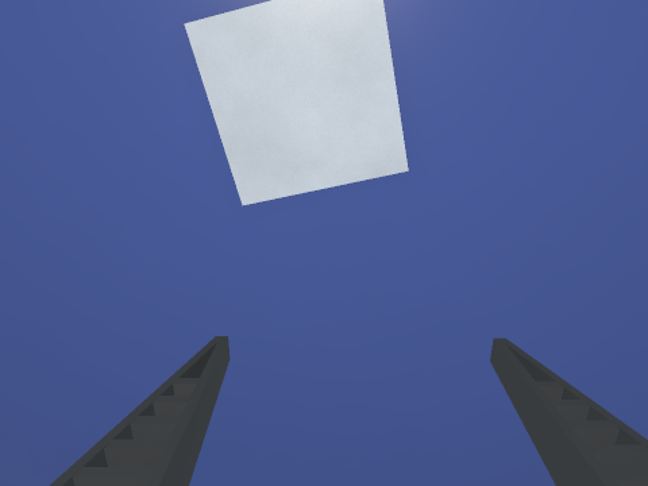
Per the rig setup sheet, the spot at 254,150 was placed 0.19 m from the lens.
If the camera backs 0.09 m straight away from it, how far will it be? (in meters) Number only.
0.28
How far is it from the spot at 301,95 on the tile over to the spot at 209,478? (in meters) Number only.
0.25
